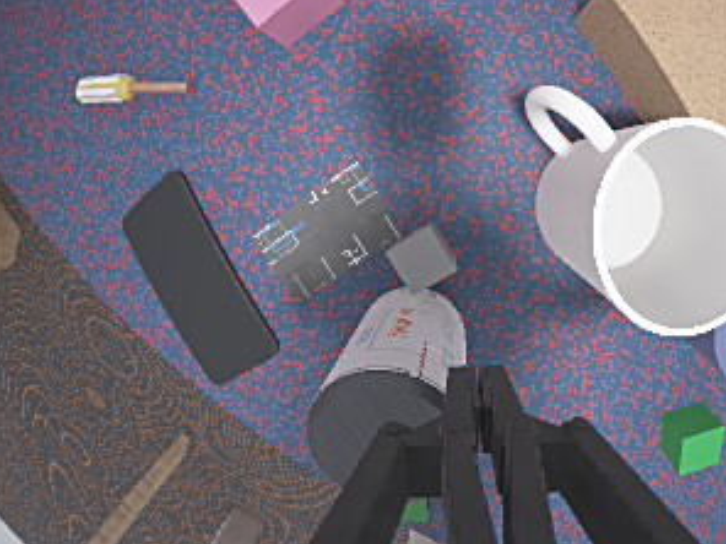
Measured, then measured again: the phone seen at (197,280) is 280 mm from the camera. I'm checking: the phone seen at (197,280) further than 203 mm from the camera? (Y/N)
Y
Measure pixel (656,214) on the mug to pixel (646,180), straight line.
As the crow flies, pixel (656,214) on the mug to pixel (646,180) is 23 mm.
